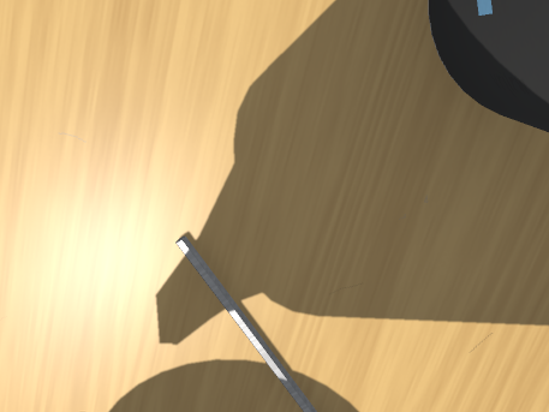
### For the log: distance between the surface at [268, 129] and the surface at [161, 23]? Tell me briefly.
approx 3.3 cm

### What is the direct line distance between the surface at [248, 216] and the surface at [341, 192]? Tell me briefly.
Close to 2.3 cm.

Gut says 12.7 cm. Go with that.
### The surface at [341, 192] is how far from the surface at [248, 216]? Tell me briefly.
About 2.3 cm, straight-line.

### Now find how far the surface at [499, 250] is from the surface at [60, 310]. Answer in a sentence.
It's about 11.3 cm.

